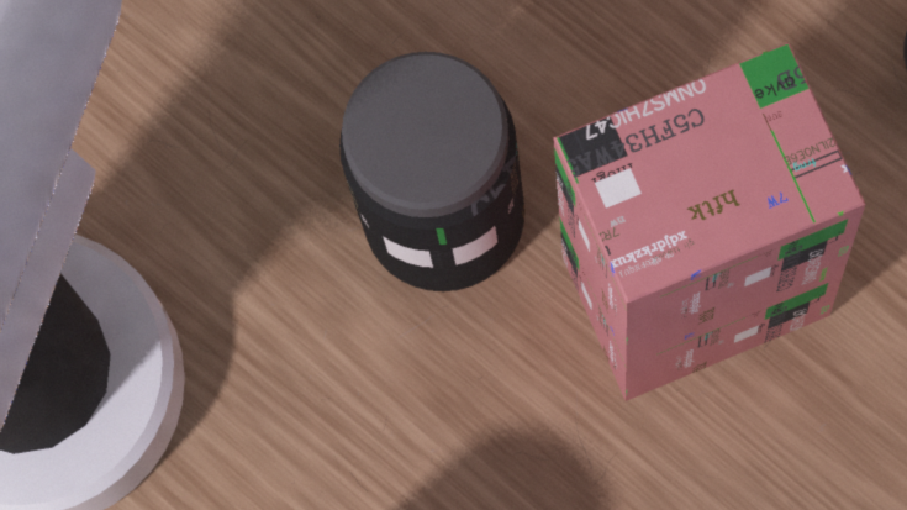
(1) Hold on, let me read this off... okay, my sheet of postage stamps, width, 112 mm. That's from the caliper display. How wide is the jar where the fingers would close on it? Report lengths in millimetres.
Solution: 66 mm
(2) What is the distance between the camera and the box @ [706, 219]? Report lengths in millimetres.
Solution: 926 mm
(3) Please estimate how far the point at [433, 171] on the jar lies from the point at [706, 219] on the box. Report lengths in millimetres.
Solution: 115 mm
